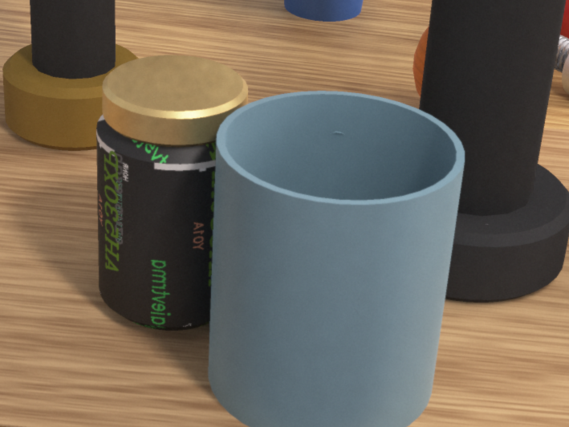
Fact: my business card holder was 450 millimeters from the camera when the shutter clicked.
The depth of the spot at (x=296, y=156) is 531 millimeters.
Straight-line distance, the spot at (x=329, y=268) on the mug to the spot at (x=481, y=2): 145 millimeters.
